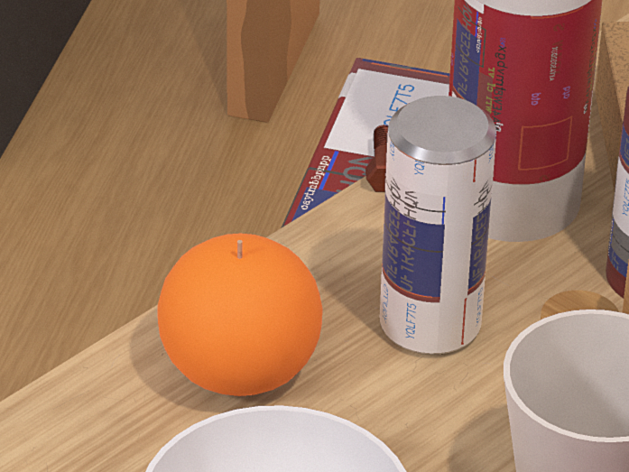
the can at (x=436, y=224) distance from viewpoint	1.4 meters.
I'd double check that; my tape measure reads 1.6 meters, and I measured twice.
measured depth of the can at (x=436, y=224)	1.6 meters.
